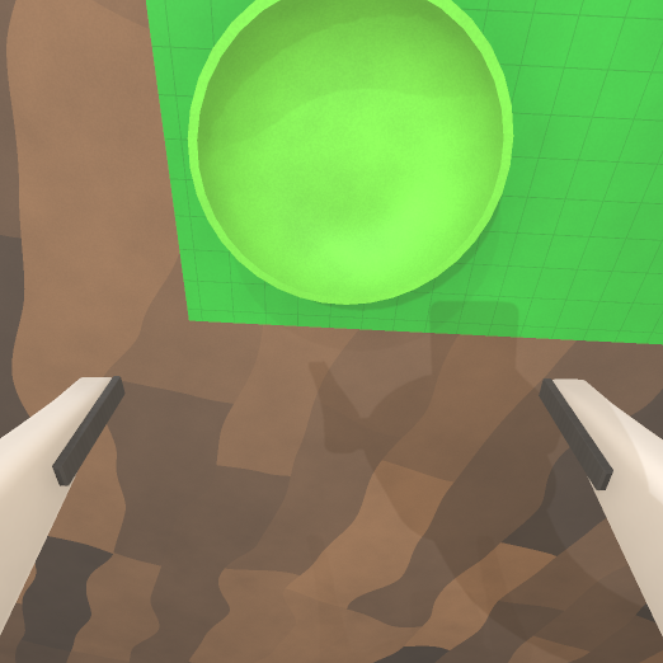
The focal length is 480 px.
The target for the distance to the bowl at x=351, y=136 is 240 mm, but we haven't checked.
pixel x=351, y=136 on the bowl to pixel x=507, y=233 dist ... 74 mm
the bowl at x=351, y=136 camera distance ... 171 mm
